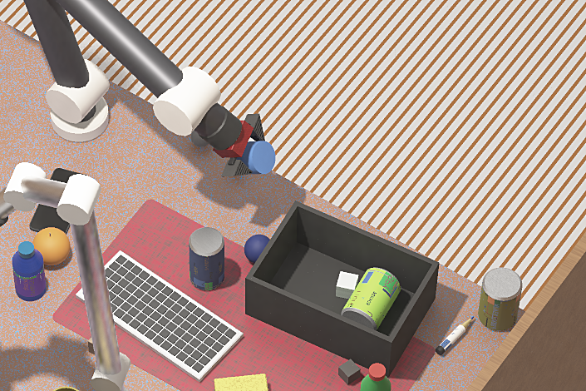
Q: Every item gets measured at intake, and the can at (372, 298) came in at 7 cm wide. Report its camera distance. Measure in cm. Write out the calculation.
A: Real size ≈ 7.0 cm, as given
Edge pixels: (355, 287), (389, 308)
Size in pixels = sqrt((389 - 355)^2 + (308 - 287)^2) = 40 px
Focal length ≈ 2610 px
Depth = focal length * real size / size in pixels = 2610 * 7.0 / 40 = 456.8 cm
